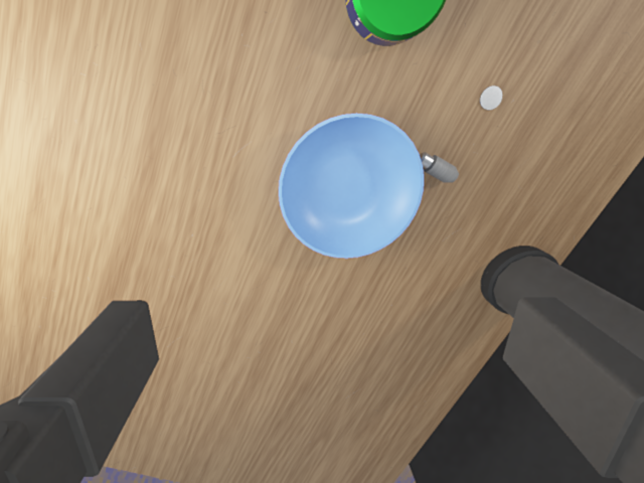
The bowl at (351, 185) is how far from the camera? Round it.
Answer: Around 38 centimetres
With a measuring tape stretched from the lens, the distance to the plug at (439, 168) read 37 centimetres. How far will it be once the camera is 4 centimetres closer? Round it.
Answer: 33 centimetres
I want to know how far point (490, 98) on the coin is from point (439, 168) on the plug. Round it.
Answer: Around 9 centimetres
